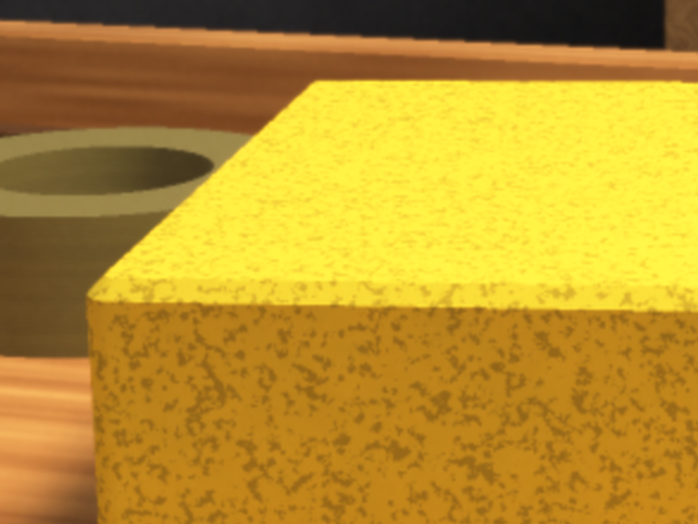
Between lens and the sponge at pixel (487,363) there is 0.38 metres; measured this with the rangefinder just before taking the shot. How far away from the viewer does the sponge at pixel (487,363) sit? 0.38 metres.
